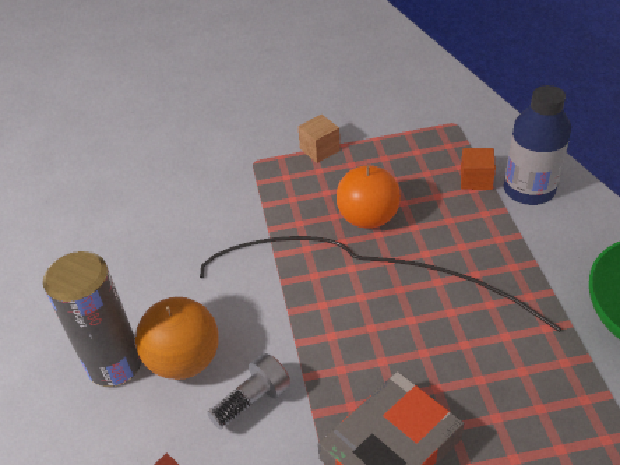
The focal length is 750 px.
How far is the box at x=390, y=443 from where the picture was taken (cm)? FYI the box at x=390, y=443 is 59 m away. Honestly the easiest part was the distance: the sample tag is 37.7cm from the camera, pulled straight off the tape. 59 m can't be right. It looks like about 59.3cm.
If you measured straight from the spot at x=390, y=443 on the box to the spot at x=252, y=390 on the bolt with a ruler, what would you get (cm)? 12.4cm
